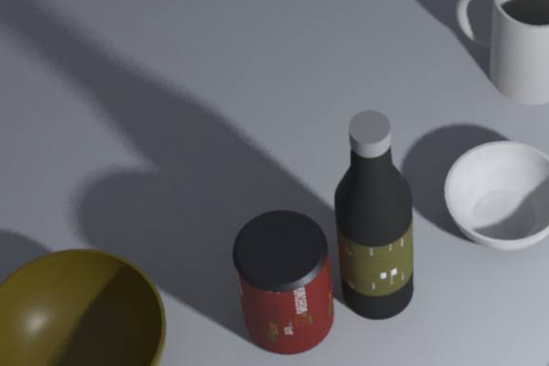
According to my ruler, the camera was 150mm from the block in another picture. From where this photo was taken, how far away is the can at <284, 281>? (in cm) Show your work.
True size ≈ 7.2 cm
Edge pixels: (238, 289), (329, 276)
Size in the image = √((329 - 238)² + (289 - 276)²) = 92 px
Focal length ≈ 1570 px
Distance = focal length × true size / size in the image = 1570 × 7.2 / 92 = 122.9 cm
